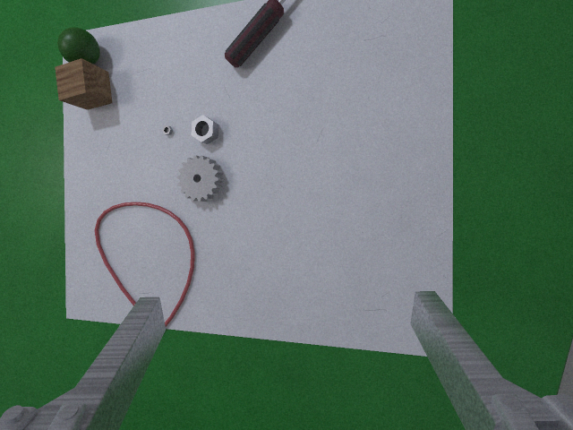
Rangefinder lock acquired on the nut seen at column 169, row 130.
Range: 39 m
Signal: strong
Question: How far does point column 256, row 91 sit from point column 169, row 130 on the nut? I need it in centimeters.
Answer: 11 centimeters

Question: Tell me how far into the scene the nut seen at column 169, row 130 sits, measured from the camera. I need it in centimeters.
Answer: About 38.7 centimeters, going by the photo. Is 39 m a typo?

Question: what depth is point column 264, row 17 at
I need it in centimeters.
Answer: 33.7 centimeters

